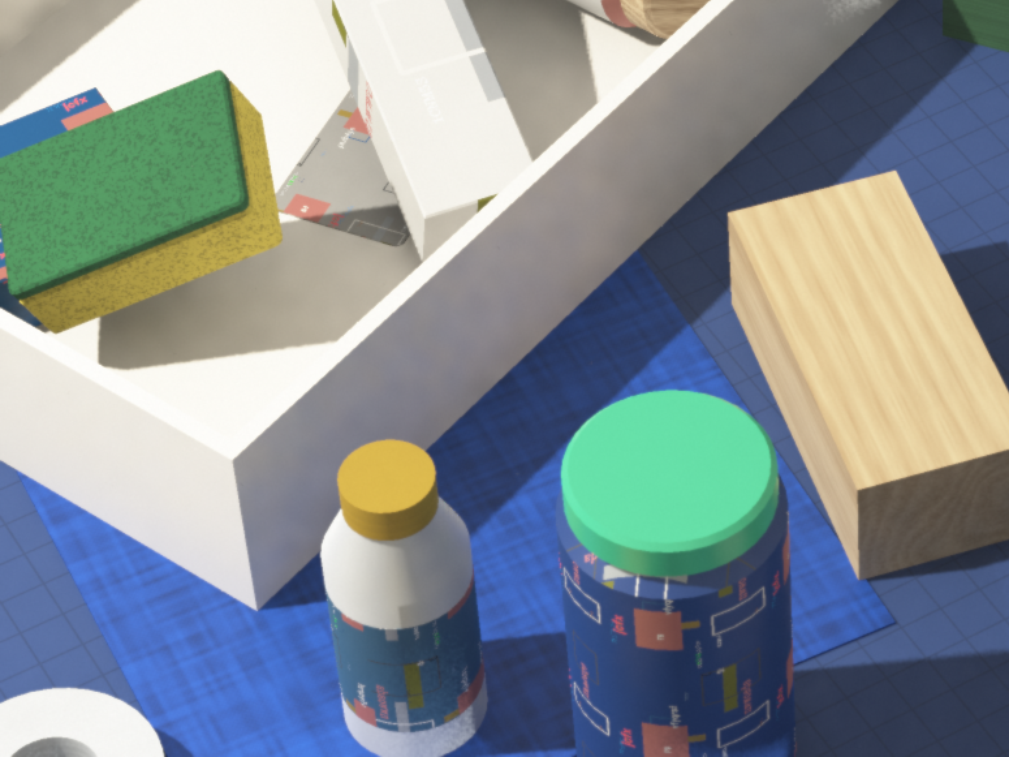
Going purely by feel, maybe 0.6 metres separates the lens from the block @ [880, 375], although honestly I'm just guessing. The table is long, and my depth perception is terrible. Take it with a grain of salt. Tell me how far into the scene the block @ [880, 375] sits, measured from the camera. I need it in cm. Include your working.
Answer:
Physical span: about 7.3 cm
Edge pixels: (784, 416), (975, 328)
Span in the image = sqrt((975 - 784)^2 + (416 - 328)^2) = 210 px
Focal length: about 4410 px
Distance from the camera = focal length * physical span / span in the image = 4410 * 7.3 / 210 = 153.3 cm
